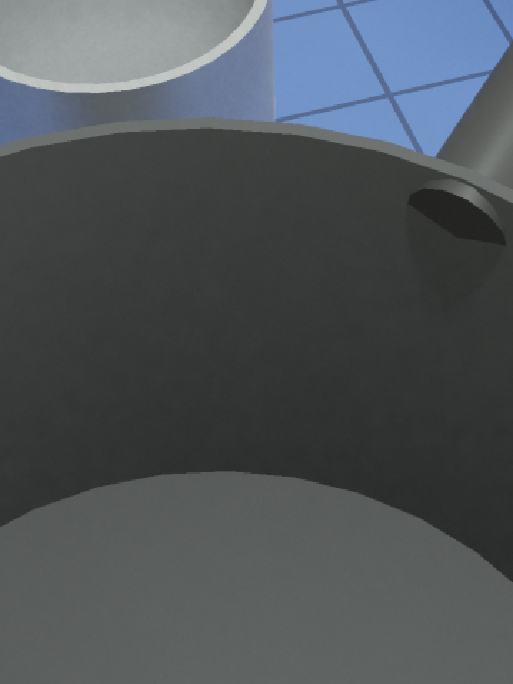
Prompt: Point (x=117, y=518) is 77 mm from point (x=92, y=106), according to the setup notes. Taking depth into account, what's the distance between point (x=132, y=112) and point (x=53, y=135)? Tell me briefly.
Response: The 3D distance between point (x=132, y=112) and point (x=53, y=135) comes to 56 mm.

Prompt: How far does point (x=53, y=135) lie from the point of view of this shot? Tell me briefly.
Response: Point (x=53, y=135) has a depth from the camera of 233 mm.

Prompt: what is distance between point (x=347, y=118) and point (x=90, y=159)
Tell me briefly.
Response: The distance from point (x=347, y=118) to point (x=90, y=159) is 141 mm.

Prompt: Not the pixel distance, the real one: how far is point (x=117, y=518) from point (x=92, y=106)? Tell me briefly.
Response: Straight-line distance, point (x=117, y=518) to point (x=92, y=106): 77 mm.

